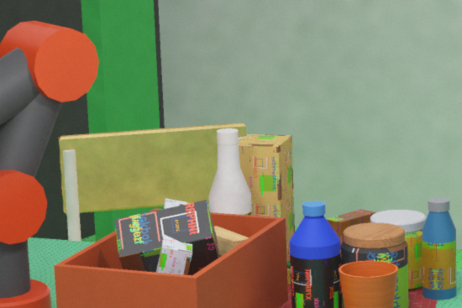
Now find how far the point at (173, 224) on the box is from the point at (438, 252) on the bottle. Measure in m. 0.39
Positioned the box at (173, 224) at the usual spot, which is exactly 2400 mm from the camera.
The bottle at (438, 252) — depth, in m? 2.54
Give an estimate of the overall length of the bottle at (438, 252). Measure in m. 0.14
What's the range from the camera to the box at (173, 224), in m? 2.4
